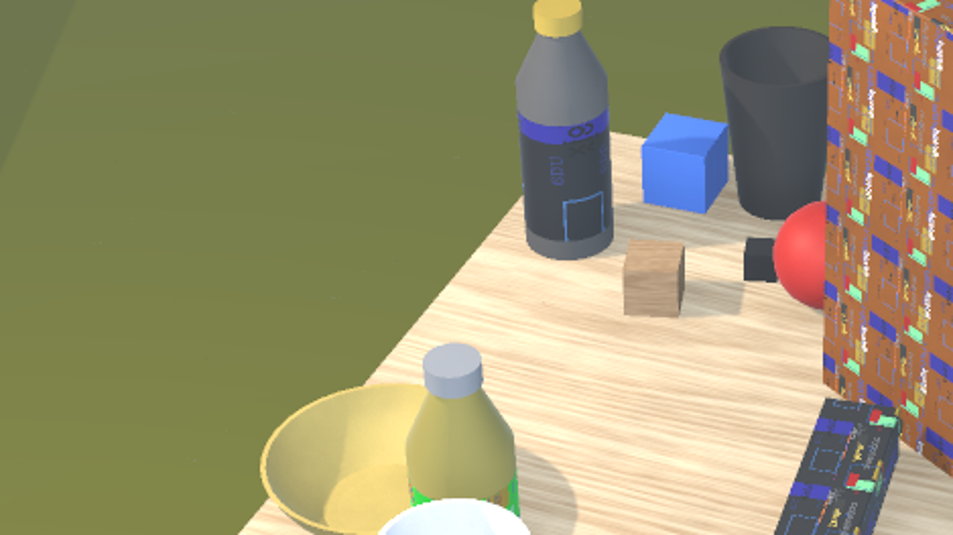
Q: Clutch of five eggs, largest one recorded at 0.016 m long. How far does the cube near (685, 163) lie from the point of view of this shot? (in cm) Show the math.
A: Actual size ~ 5.9 cm
Opposite edges: (643, 163), (728, 163)
Size in the image = 728 - 643 = 85 px
Focal length ~ 2590 px
Depth = focal length * actual size / size in the image = 2590 * 5.9 / 85 = 179.8 cm
